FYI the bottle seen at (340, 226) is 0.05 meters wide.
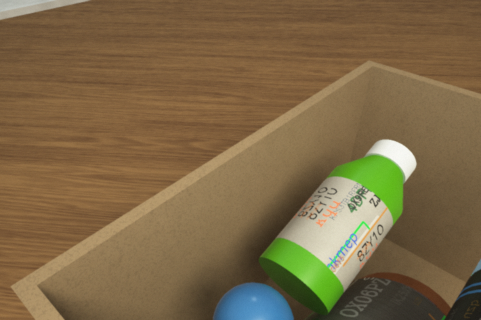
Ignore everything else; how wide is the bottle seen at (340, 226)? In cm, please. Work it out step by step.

True size ≈ 5.0 cm (given)
So the width is 5.0 cm.
